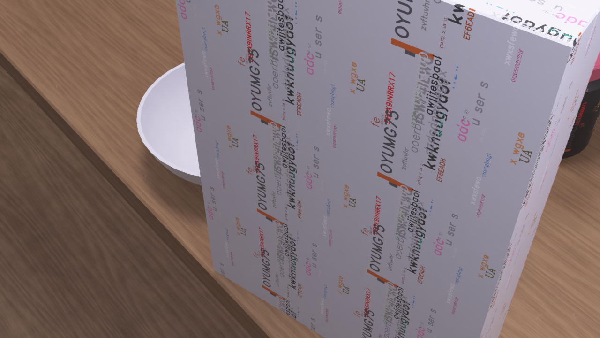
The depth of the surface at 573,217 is 57.6 centimetres.
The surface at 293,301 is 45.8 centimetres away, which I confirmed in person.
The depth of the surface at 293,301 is 45.8 centimetres.
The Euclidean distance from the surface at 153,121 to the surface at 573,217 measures 31.7 centimetres.
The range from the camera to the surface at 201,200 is 54.4 centimetres.
